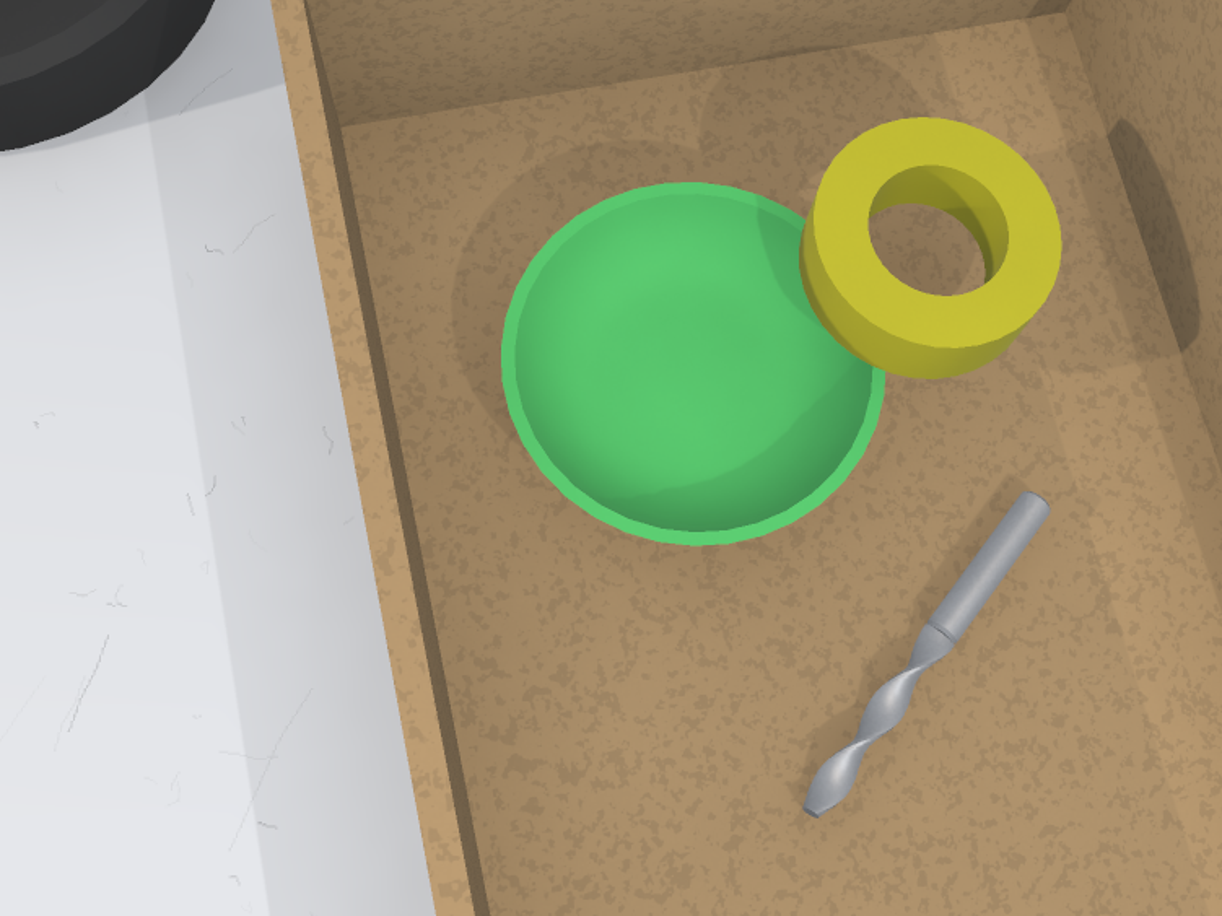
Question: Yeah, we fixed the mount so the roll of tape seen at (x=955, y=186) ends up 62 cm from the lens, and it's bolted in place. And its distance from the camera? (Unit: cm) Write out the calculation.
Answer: Distance ≈ 62.0 cm (given)
There's nothing to calculate: the depth is 62.0 cm.
